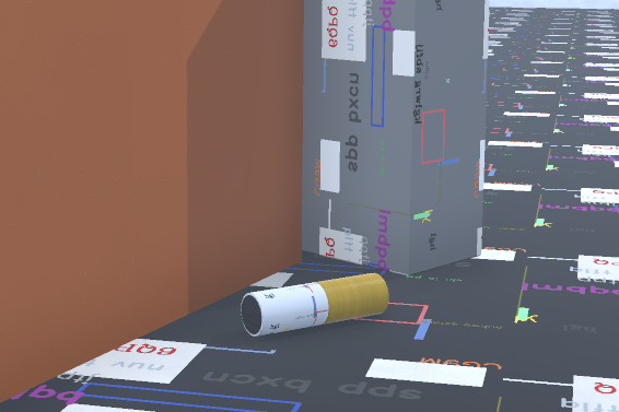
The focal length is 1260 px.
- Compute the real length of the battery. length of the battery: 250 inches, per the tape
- It looks closer to 2.6 inches, so I'd double-check that 250 inches.
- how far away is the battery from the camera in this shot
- roughly 20.9 inches
